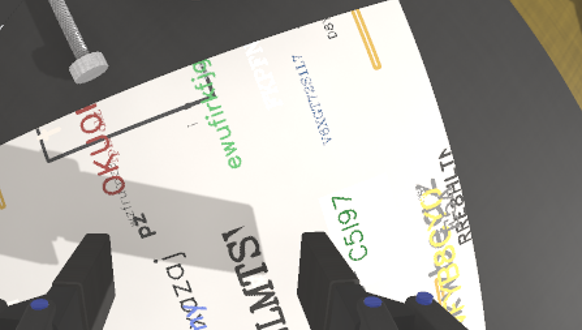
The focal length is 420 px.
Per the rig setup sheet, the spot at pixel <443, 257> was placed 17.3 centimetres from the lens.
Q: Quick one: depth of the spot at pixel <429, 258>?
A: 17.2 centimetres
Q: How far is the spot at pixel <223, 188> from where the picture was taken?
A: 15.7 centimetres
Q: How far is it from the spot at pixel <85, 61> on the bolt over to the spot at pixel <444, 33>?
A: 14.4 centimetres
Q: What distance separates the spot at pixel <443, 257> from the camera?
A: 17.3 centimetres
